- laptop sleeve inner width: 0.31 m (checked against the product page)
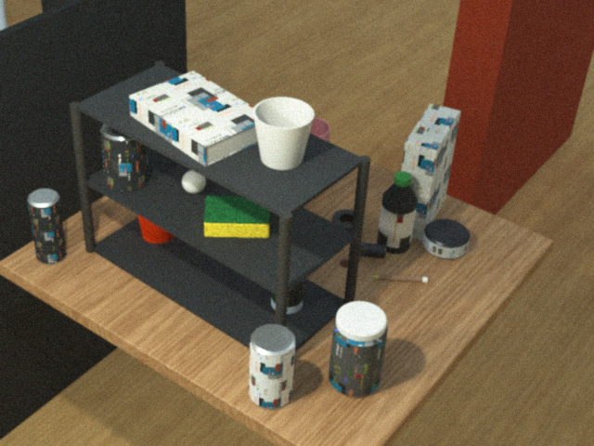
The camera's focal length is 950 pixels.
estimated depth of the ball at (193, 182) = 1.58 m.
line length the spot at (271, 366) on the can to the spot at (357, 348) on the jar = 0.13 m.
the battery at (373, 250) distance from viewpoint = 1.73 m.
